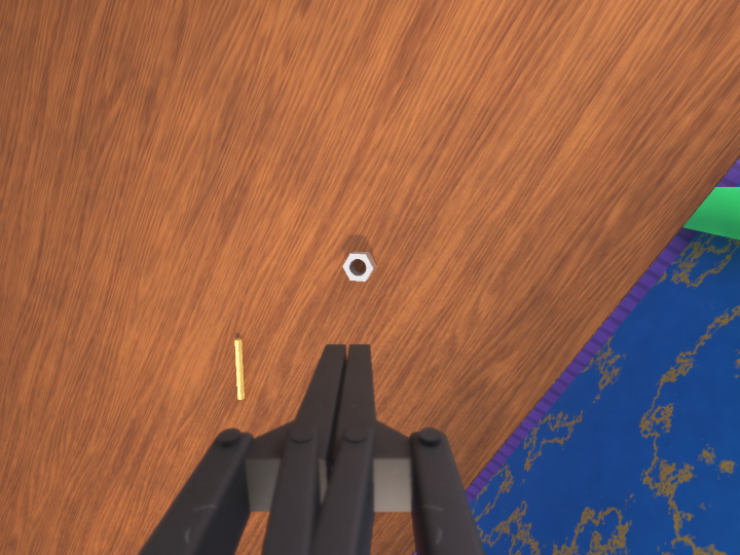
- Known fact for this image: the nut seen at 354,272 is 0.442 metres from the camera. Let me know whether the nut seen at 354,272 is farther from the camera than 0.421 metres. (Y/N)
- Y.
